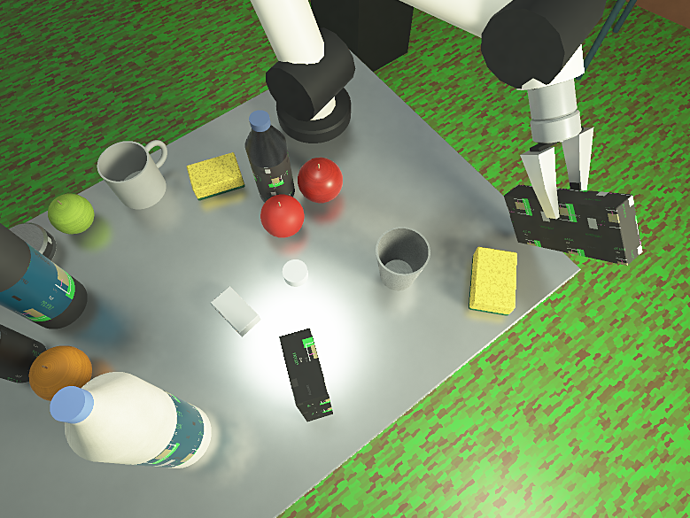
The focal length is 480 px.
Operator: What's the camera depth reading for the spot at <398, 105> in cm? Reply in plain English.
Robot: That's 95.8cm.
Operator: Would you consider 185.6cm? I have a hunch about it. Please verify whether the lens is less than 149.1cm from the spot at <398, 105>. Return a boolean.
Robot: true
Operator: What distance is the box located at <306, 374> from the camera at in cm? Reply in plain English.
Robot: Close to 56.3cm.
